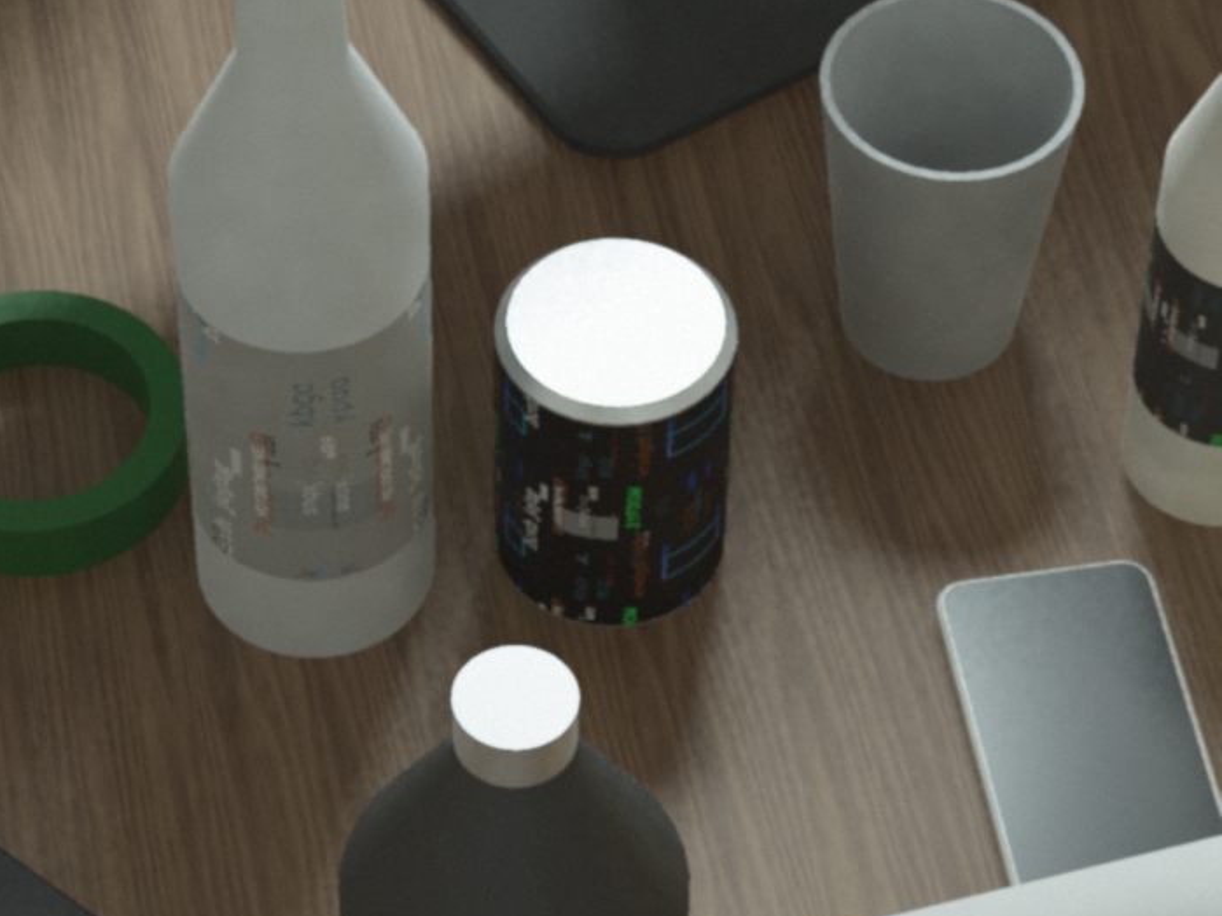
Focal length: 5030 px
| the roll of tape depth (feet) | 5.2 |
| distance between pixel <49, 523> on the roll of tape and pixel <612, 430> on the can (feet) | 0.6 |
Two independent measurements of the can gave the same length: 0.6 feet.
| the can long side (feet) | 0.6 |
